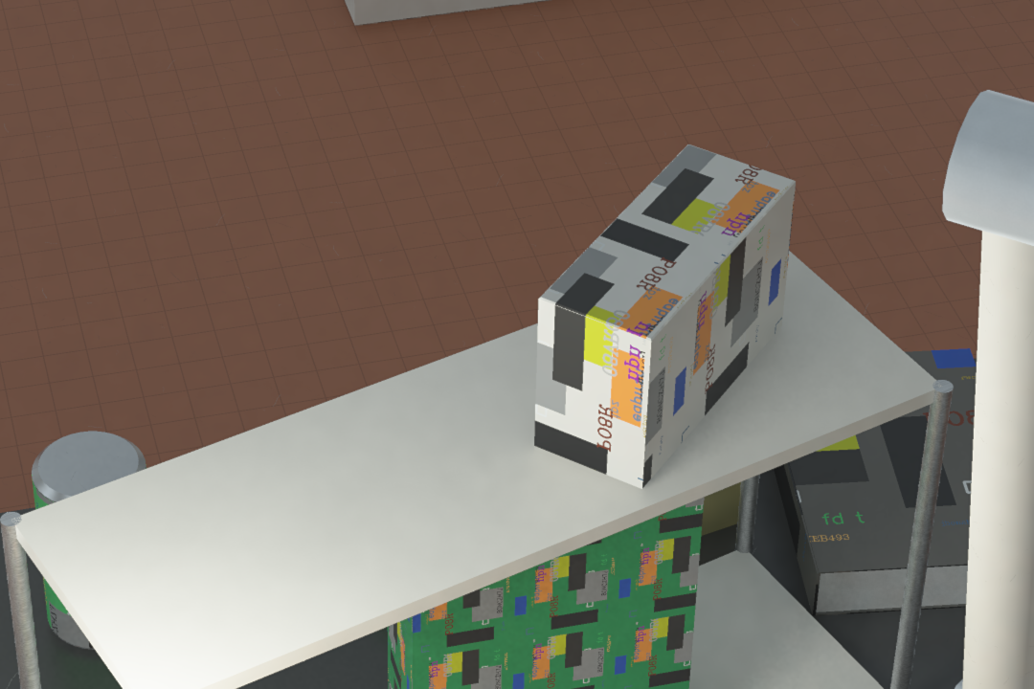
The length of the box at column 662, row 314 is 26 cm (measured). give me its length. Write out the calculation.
Physical size = 26.0 cm (as stated)
There's nothing to calculate: the length is 26.0 cm.
